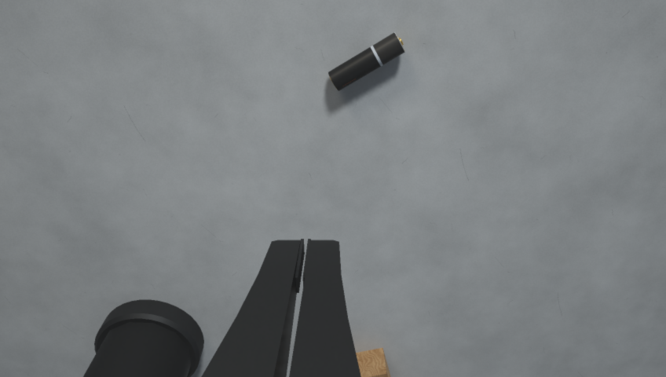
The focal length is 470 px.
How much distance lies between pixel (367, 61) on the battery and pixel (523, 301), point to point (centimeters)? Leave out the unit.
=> 25.7
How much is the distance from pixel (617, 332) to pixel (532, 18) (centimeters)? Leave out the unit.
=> 30.4
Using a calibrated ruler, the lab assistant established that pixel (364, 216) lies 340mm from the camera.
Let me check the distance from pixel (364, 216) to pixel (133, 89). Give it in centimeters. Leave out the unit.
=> 17.6
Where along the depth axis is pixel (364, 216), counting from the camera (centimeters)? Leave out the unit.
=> 34
